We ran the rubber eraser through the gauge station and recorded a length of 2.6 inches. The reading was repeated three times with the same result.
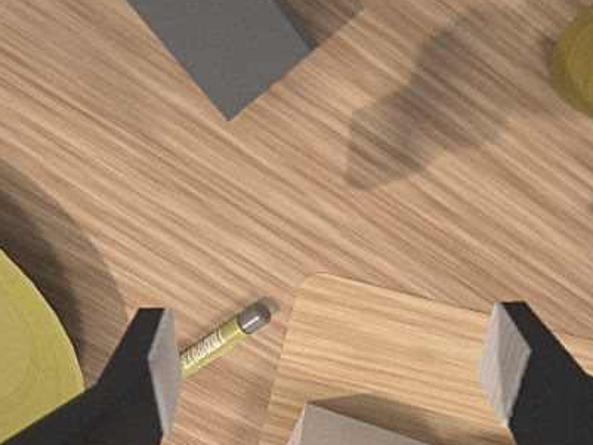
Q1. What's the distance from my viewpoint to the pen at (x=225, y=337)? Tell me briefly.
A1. In camera coordinates, the pen at (x=225, y=337) has a depth of 7.3 inches.

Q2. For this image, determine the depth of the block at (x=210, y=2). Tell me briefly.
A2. The range from the camera to the block at (x=210, y=2) is 4.9 inches.

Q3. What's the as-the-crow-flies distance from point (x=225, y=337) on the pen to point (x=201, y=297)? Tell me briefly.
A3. Measured point to point, point (x=225, y=337) on the pen and point (x=201, y=297) are 0.7 inches apart.

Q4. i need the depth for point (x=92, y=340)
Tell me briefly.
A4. Measured from the camera, point (x=92, y=340) is 8.1 inches away.

